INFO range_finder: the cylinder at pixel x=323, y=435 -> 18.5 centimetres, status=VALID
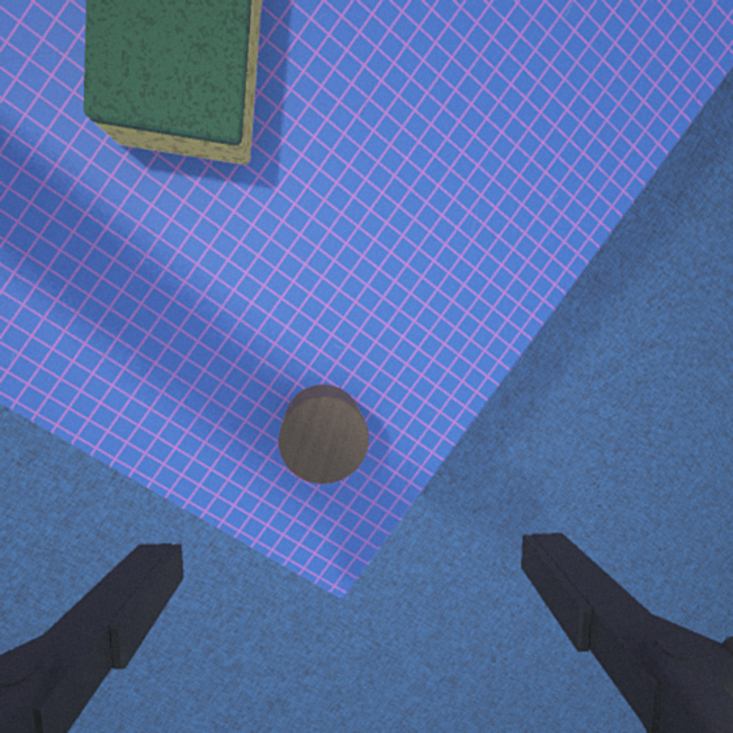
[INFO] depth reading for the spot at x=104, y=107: 16.2 centimetres
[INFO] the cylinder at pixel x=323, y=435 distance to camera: 18.5 centimetres
